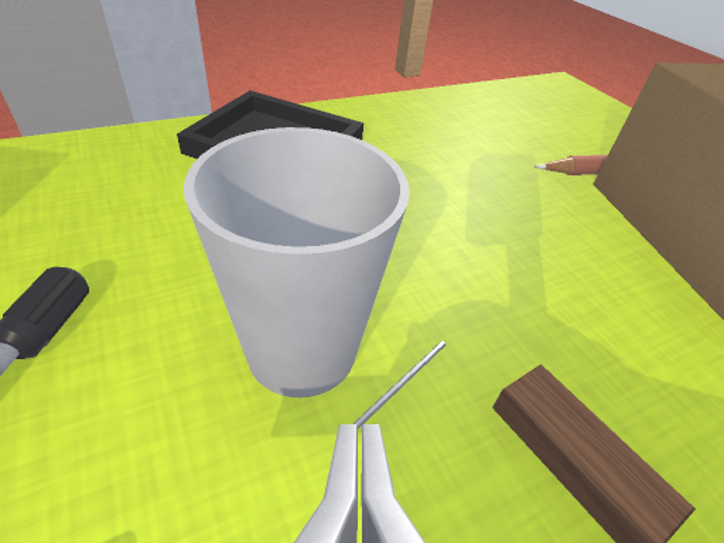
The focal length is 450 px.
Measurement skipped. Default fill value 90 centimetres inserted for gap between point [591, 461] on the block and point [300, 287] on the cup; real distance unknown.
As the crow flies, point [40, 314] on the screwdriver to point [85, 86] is 145.4 centimetres.
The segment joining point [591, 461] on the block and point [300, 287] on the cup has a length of 12.7 centimetres.
